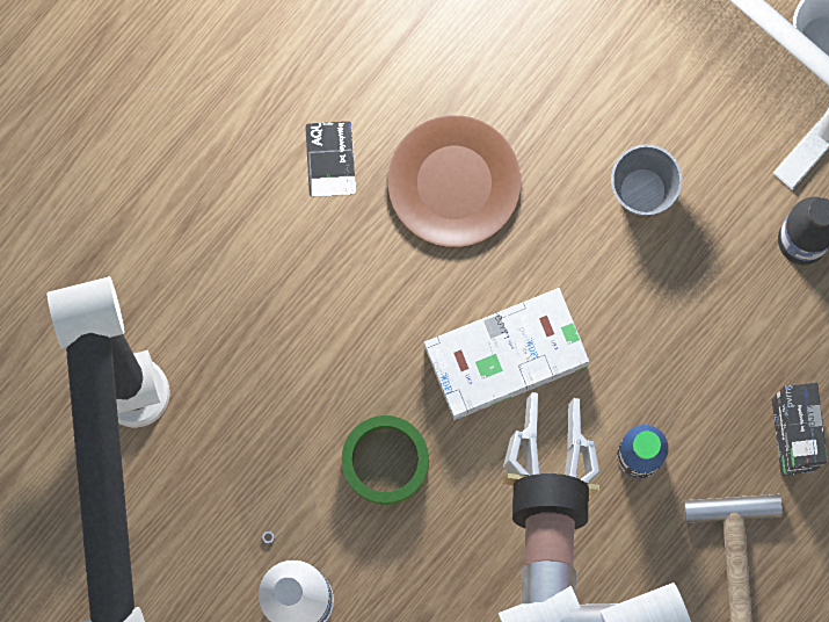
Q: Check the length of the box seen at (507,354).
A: ~0.6 ft
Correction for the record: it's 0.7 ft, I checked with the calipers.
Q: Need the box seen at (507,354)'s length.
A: 0.7 ft
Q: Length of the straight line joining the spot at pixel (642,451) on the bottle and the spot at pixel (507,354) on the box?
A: ~0.9 ft
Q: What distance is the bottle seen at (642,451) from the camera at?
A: ~16.7 ft
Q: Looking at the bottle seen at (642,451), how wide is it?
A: ~0.2 ft
